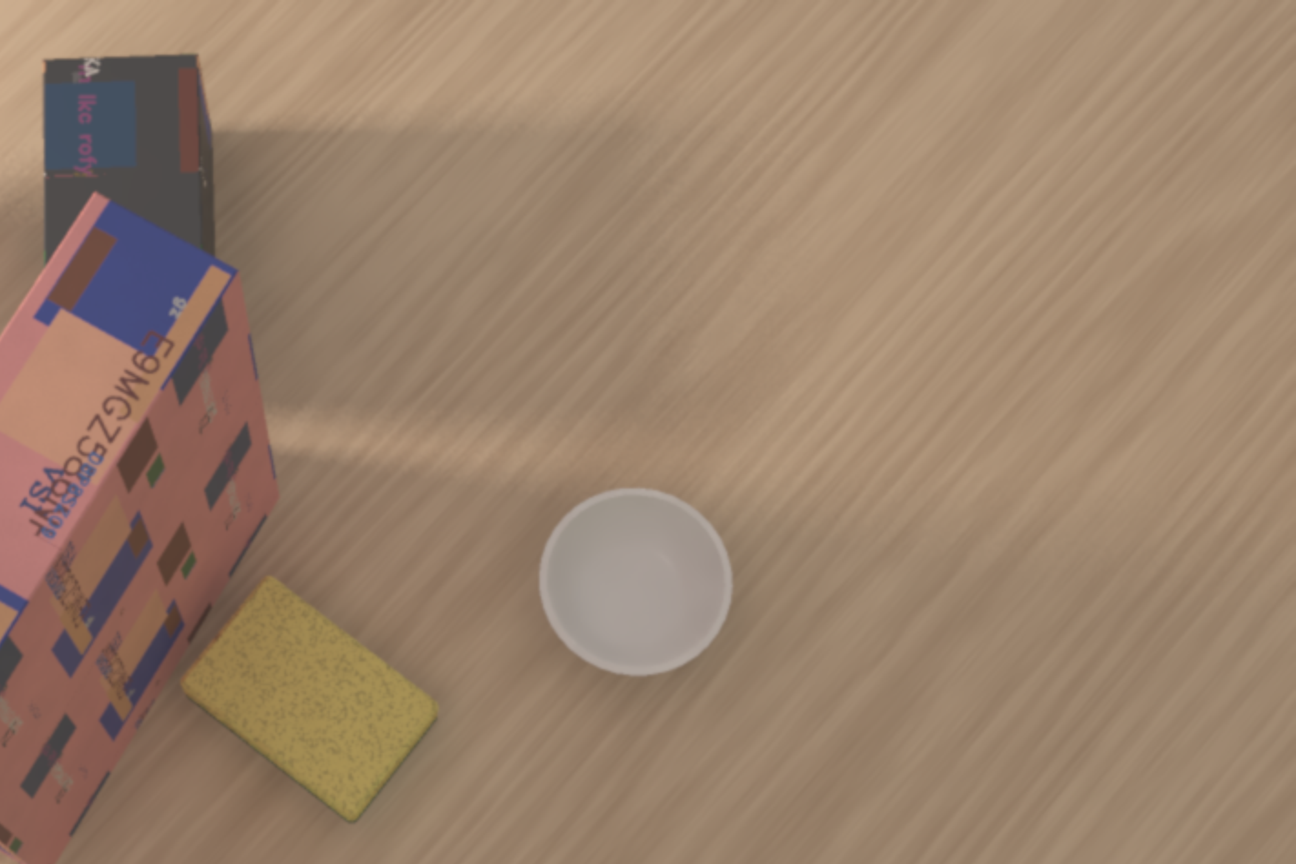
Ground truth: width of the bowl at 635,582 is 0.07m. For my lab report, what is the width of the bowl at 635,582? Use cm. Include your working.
Actual size = 7.0 cm (as stated)
There's nothing to calculate: the width is 7.0 cm.
